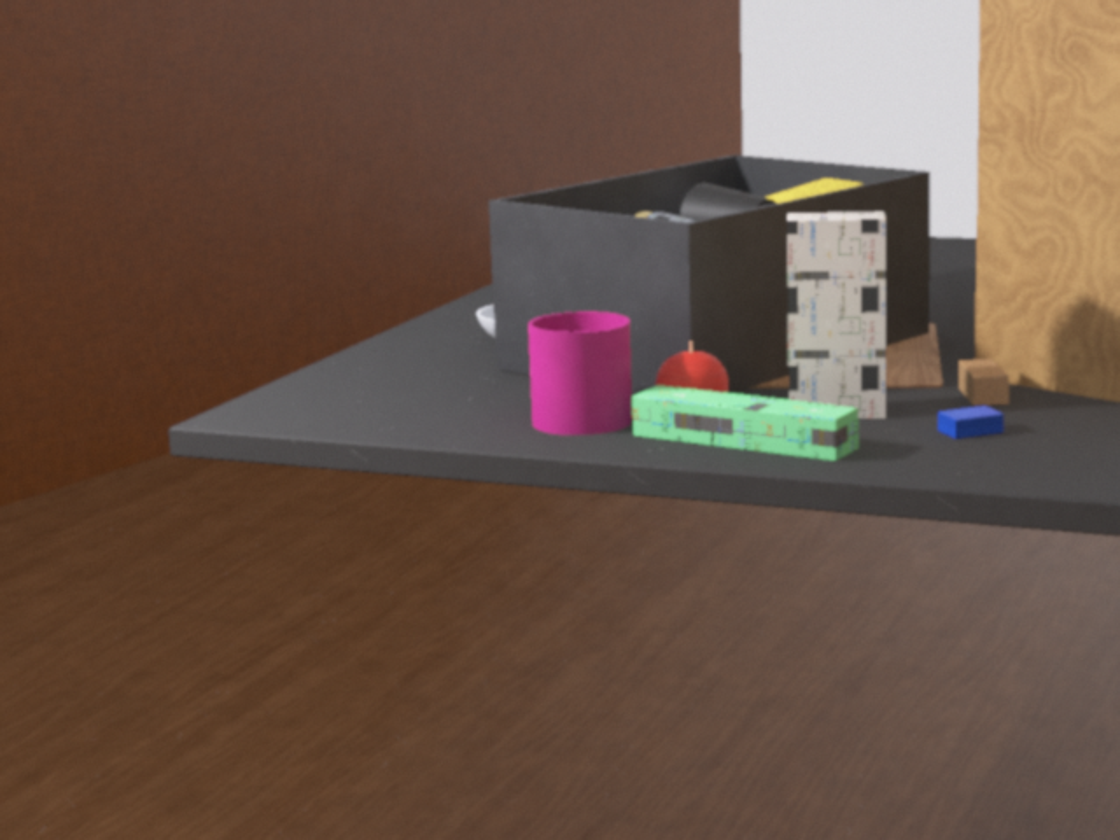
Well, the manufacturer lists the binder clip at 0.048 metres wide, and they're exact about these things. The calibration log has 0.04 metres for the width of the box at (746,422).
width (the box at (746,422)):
0.04 metres
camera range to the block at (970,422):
1.64 metres
